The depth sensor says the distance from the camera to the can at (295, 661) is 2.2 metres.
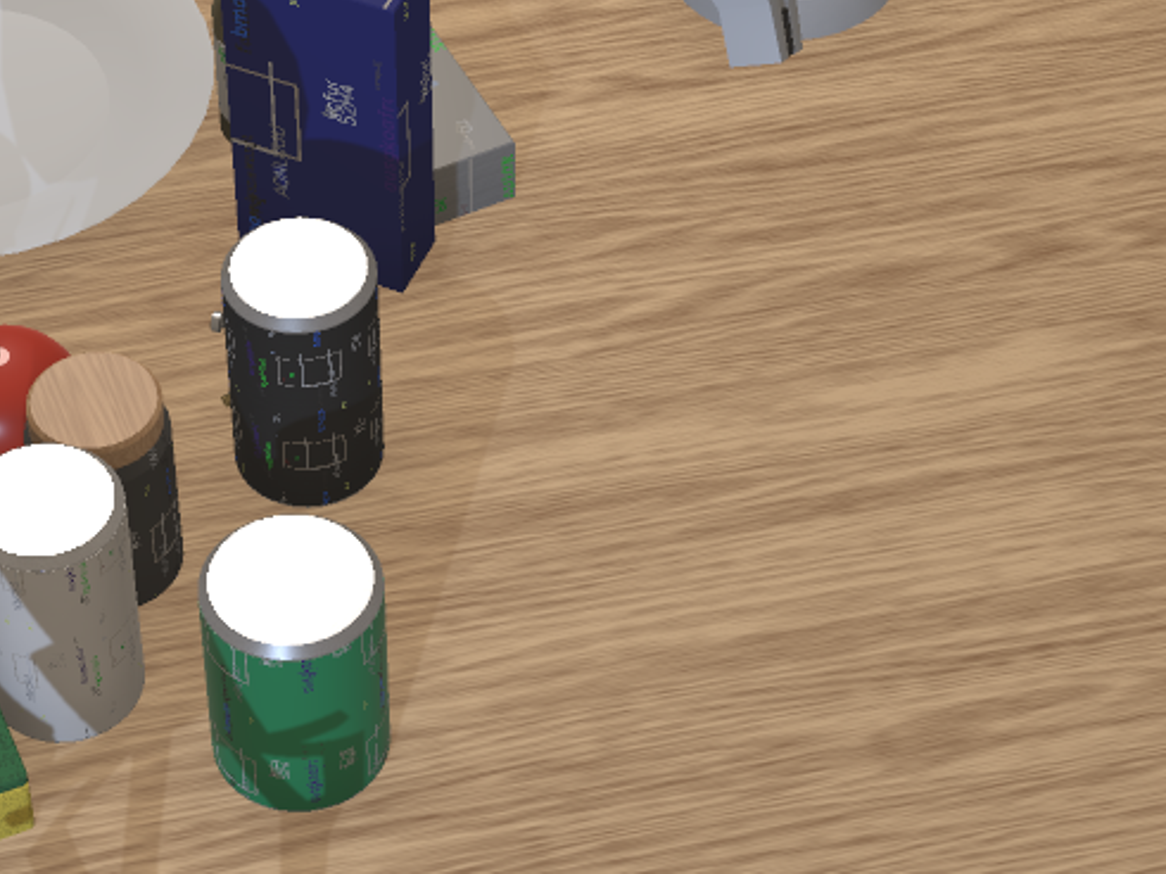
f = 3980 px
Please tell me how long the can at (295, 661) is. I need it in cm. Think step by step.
Distance = 220.0 cm (from the question)
Edges: (286, 514), (303, 810)
Apparent size = √((303 − 286)² + (810 − 514)²) = 296 px
True size = distance × apparent size / focal length = 220.0 × 296 / 3980 = 16.4 cm
